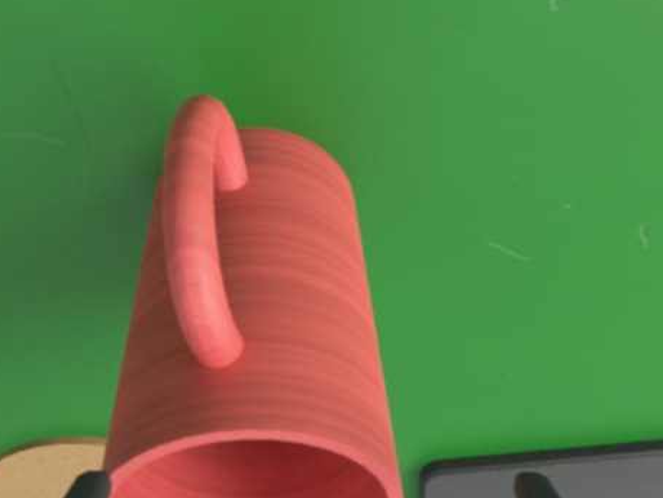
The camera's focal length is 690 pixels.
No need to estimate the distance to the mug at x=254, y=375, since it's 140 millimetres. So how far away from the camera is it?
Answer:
140 millimetres
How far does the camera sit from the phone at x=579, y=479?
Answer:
349 millimetres
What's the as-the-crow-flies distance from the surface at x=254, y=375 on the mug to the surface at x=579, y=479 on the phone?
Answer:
266 millimetres
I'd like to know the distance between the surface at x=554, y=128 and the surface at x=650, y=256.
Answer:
75 millimetres
